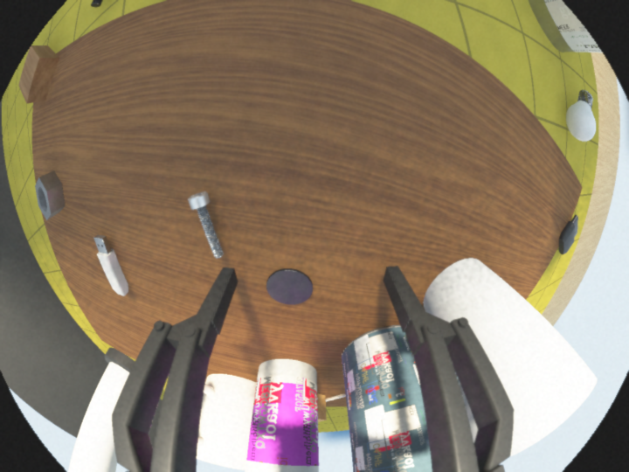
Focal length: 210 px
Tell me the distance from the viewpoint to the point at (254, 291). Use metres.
Maybe 0.12 metres.
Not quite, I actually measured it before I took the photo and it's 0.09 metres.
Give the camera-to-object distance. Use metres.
0.09 metres from the camera.
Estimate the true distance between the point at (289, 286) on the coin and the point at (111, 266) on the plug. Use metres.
It comes to 0.1 metres.
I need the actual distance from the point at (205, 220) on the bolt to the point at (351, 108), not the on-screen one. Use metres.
0.06 metres
